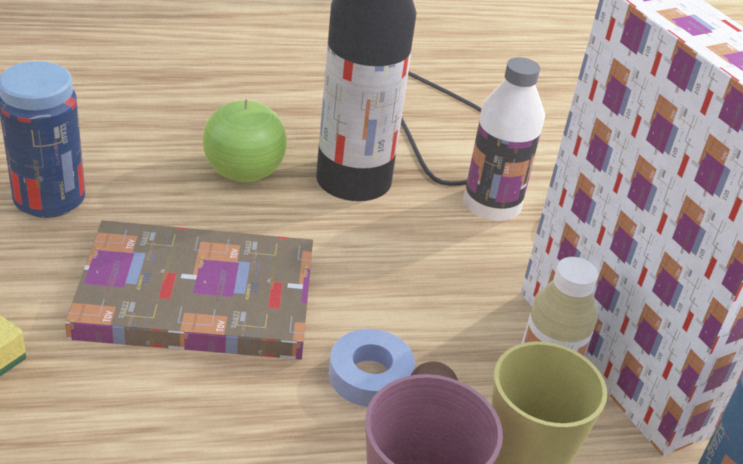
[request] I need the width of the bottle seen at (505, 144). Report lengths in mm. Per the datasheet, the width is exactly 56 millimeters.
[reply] 56 millimeters
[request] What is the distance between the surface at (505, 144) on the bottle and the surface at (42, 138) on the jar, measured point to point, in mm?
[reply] 403 millimeters
